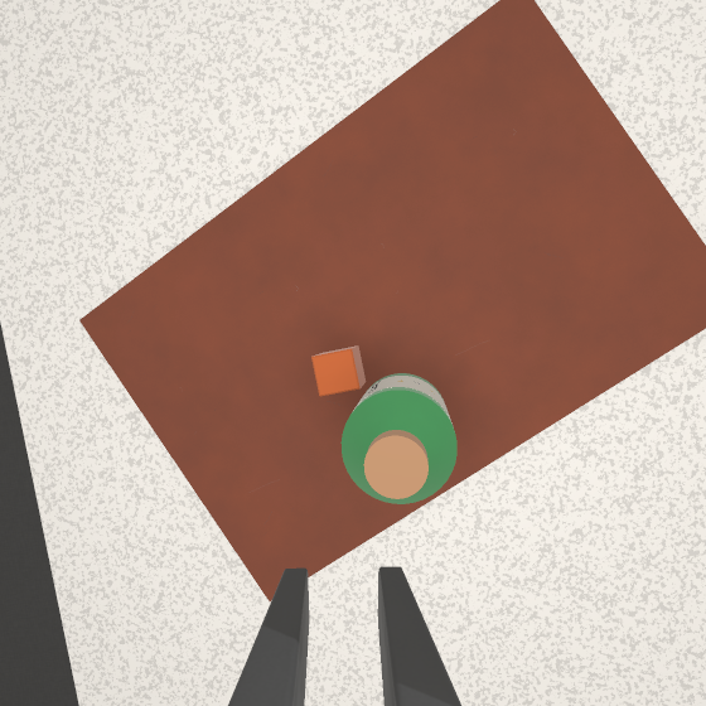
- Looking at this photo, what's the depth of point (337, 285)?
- It's about 14.6 inches away.
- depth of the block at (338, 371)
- Close to 13.1 inches.
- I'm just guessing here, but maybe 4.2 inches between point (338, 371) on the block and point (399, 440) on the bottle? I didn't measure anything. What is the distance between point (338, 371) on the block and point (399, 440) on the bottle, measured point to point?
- About 3.9 inches.
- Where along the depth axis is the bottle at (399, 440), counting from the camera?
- The depth is 9.6 inches.
